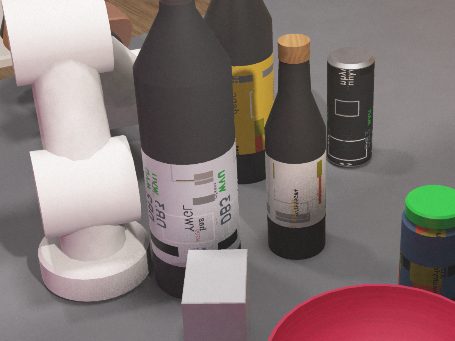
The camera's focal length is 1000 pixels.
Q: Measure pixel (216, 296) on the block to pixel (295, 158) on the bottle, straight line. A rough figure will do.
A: around 0.18m
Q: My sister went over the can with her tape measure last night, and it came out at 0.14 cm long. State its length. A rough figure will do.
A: 0.14 cm can't be right. It looks like about 0.14m.
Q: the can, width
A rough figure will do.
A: around 0.05m
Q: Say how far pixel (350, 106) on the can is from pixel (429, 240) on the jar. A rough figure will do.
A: around 0.26m
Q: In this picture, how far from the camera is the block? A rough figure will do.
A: around 0.84m
